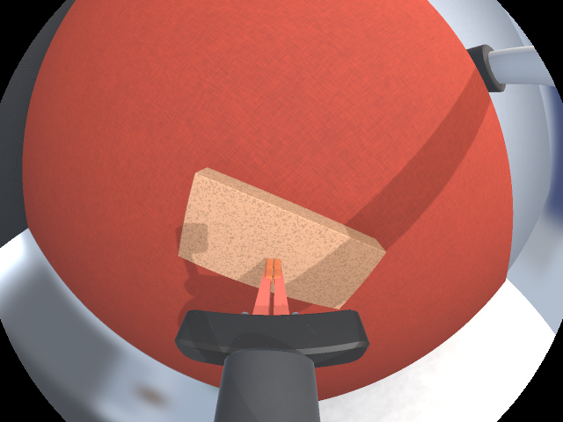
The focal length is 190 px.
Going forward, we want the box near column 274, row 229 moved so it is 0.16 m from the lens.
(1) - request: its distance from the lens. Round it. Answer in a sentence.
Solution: The distance from the camera to the box near column 274, row 229 is 0.18 m.
